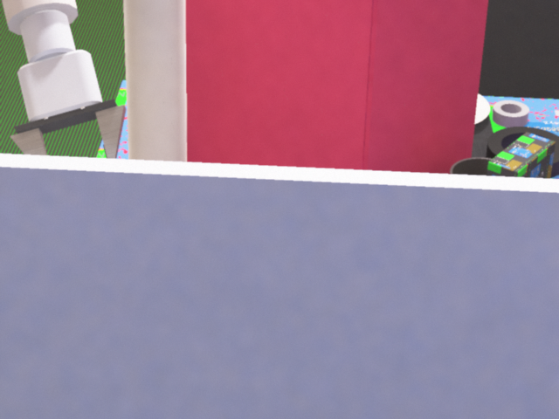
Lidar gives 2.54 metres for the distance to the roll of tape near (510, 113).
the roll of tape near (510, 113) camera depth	2.54 metres
